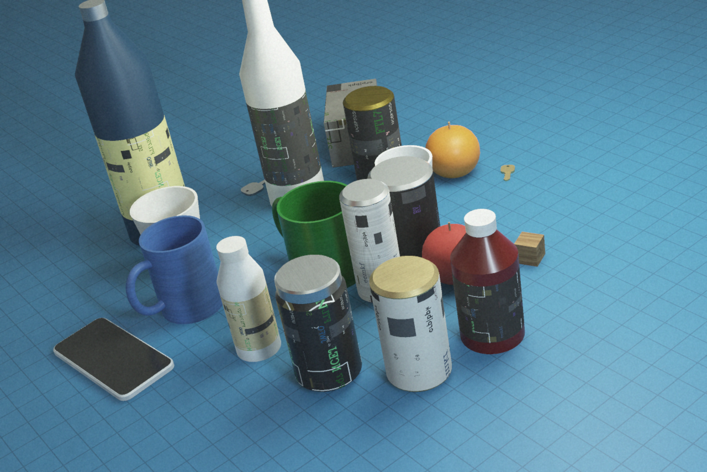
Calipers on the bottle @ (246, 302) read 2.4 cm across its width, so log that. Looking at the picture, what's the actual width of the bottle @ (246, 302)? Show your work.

Physical span = 2.4 cm (your figure)
Answer: 2.4 cm
